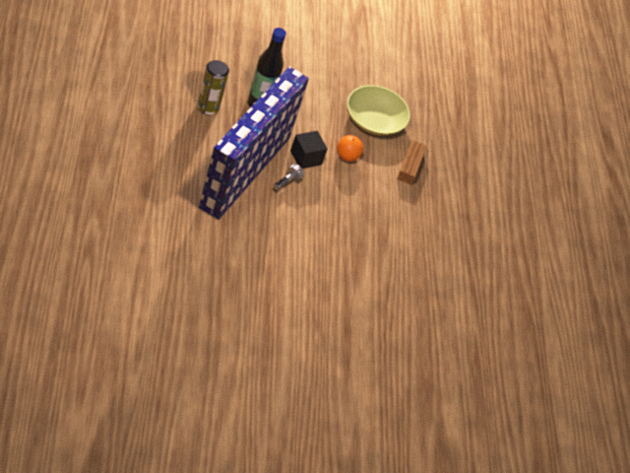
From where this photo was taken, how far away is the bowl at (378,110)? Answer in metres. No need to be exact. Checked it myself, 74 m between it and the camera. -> About 3 m, going by the photo. Is 74 m a typo?
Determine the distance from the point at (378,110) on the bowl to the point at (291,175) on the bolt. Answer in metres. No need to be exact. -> 0.3 m
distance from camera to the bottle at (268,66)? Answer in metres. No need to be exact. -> 2.8 m
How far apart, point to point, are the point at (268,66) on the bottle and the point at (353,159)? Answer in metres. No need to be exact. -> 0.3 m
